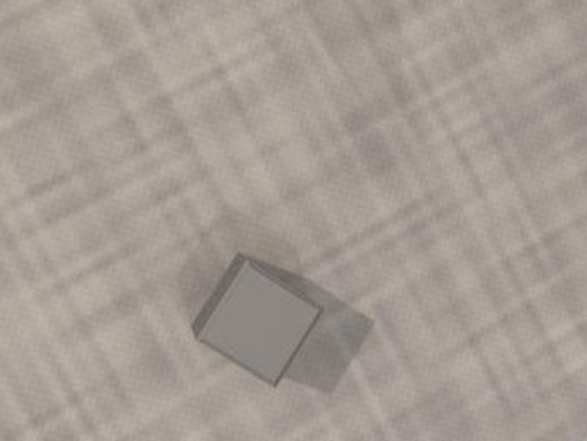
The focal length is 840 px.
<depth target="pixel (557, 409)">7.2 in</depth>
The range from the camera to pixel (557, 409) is 7.2 in.
